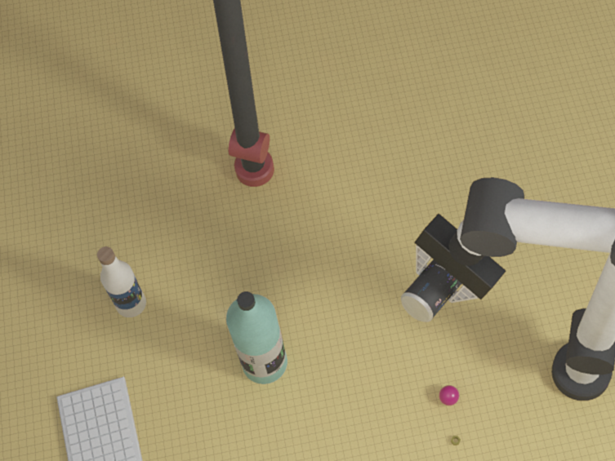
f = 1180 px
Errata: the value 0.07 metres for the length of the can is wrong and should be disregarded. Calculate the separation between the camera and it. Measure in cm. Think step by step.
Physical span ≈ 9.6 cm
Edges: (410, 314), (447, 271)
Span in pixels = √((447 - 410)² + (314 - 271)²) = 57 px
Depth = focal length × physical span / span in pixels = 1180 × 9.6 / 57 = 198.7 cm
